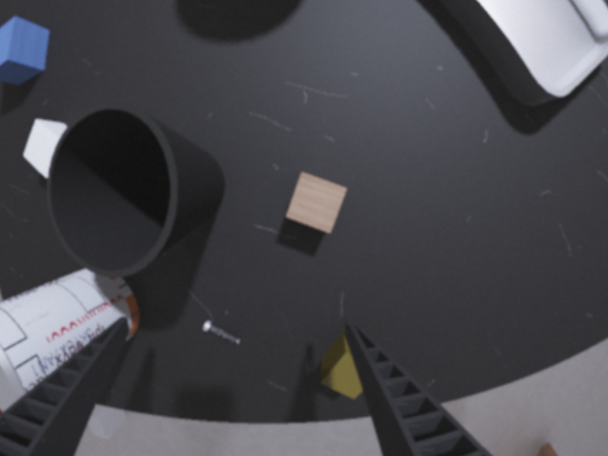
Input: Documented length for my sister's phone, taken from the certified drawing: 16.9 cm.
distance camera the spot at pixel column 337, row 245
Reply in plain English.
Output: The spot at pixel column 337, row 245 has a depth from the camera of 18.3 cm.
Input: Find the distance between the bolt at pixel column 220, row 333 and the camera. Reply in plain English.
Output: The camera sees the bolt at pixel column 220, row 333 at a depth of 19.1 cm.
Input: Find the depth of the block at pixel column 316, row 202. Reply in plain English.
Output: The block at pixel column 316, row 202 has a depth from the camera of 15.5 cm.
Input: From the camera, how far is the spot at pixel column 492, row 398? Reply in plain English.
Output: Measured from the camera, the spot at pixel column 492, row 398 is 119.8 cm away.
